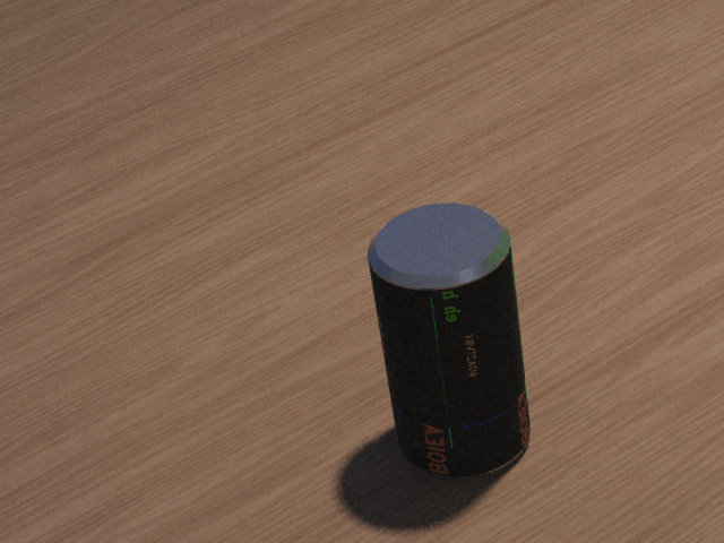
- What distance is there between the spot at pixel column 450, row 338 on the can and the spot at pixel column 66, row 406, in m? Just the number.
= 0.247
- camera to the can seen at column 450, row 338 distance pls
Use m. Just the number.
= 0.817
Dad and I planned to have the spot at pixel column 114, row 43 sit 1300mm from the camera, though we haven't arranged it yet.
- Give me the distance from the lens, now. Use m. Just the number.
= 1.294
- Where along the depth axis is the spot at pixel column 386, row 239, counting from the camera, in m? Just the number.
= 0.83
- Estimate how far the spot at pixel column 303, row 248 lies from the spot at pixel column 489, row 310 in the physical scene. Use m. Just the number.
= 0.254
